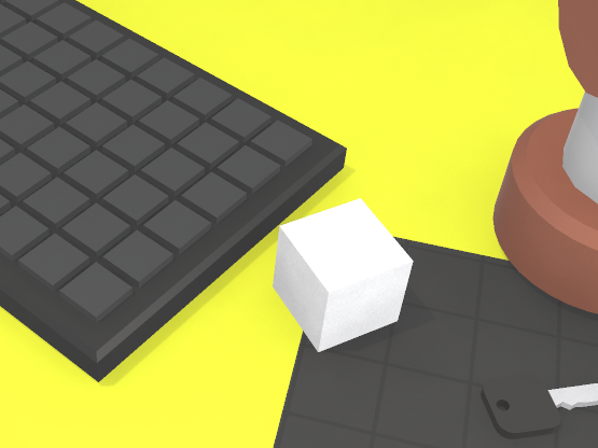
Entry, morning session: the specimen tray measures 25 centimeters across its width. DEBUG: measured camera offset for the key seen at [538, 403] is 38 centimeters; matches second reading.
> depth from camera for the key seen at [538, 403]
38 centimeters
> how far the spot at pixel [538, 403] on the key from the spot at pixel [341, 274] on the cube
8.8 centimeters
